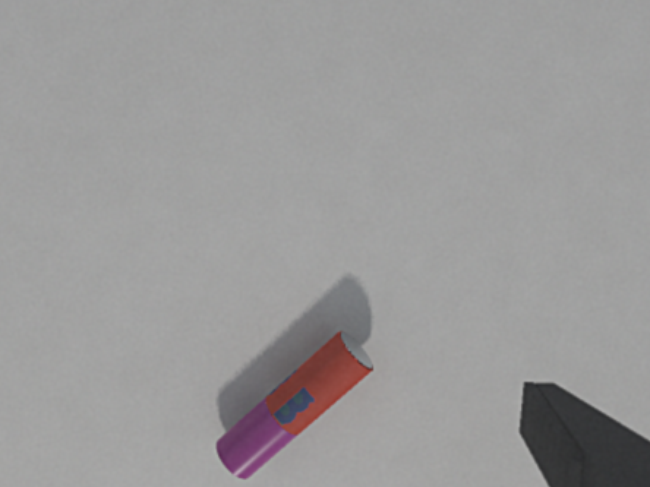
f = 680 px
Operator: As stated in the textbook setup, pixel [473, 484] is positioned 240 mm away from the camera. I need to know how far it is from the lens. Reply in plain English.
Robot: The depth of pixel [473, 484] is 240 mm.
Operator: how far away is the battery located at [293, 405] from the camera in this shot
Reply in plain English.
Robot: The scene depth at the battery located at [293, 405] is 209 mm.
